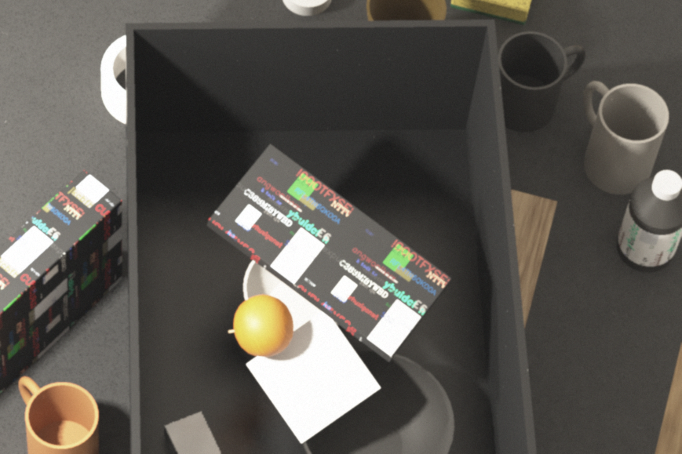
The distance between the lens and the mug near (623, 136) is 10.2 feet.
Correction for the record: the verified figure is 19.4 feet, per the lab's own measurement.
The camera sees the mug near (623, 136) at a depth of 19.4 feet.
